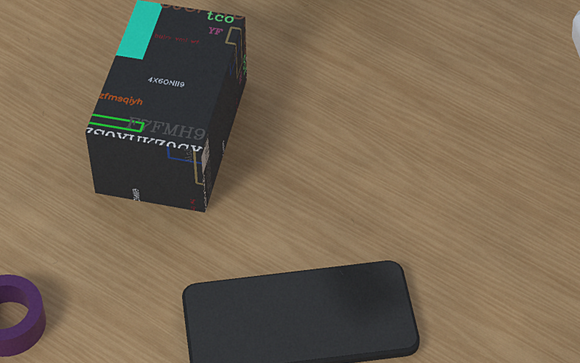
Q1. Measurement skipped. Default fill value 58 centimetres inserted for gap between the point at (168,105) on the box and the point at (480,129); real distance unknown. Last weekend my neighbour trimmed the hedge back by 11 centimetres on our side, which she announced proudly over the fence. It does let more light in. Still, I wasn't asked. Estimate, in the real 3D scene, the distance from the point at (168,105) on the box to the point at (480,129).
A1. 22.3 centimetres

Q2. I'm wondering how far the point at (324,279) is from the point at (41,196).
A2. 20.1 centimetres

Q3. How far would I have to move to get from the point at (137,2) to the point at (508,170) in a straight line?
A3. 27.7 centimetres

